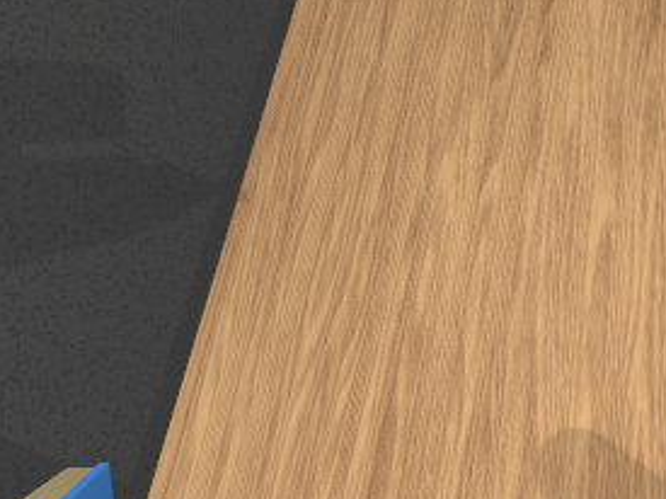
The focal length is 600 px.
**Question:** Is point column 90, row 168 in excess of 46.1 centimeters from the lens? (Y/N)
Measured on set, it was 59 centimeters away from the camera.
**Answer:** Y

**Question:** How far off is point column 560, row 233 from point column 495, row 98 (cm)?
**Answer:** Straight line: 15.7 centimeters.

